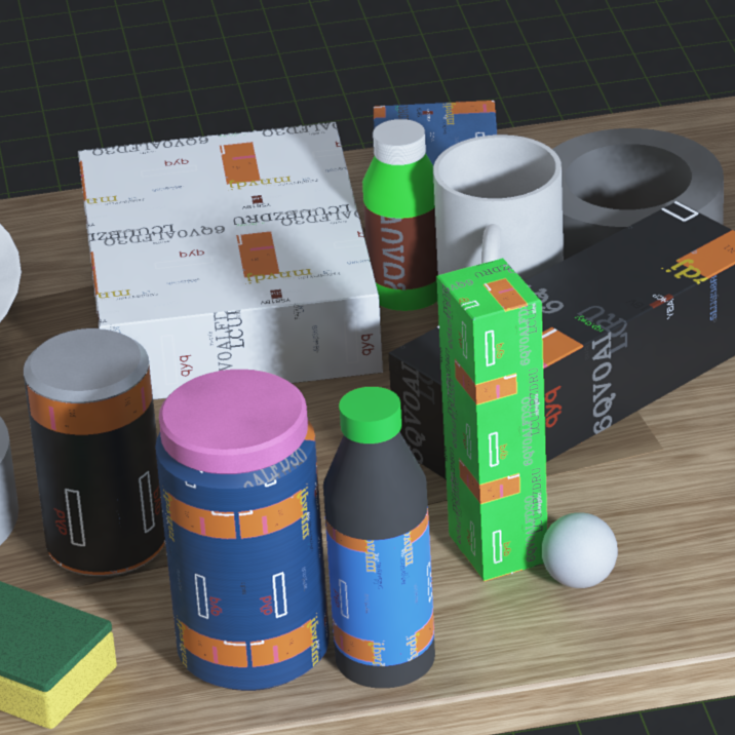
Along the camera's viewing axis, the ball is 1.79 metres out.
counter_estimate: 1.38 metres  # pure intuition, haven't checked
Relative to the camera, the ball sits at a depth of 1.79 metres.
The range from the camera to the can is 1.79 metres.
